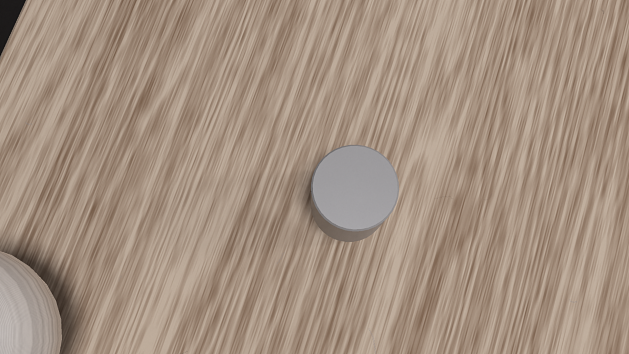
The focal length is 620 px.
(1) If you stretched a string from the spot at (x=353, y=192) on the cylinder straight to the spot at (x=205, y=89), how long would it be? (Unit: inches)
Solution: 3.5 inches
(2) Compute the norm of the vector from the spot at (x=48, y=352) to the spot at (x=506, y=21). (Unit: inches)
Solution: 8.9 inches
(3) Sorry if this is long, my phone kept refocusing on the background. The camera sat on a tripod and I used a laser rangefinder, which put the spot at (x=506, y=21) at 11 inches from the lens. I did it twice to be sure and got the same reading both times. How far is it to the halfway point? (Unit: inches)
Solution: 5.5 inches
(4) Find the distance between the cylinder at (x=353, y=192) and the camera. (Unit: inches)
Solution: 8.8 inches
